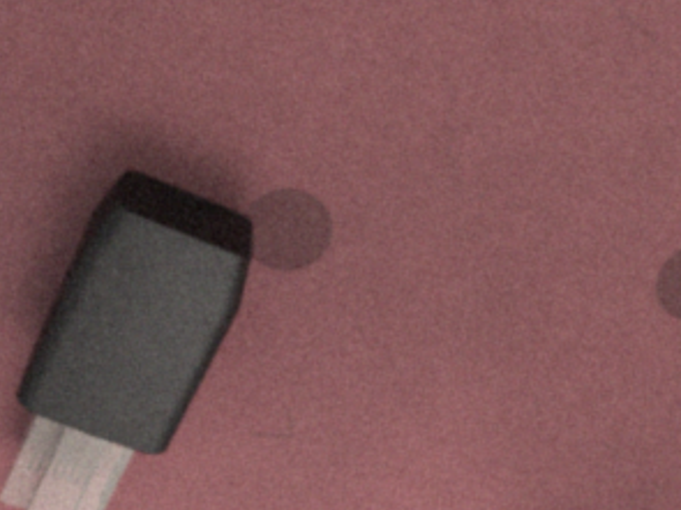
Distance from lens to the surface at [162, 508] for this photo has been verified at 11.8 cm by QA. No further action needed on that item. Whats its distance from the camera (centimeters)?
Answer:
11.8 cm
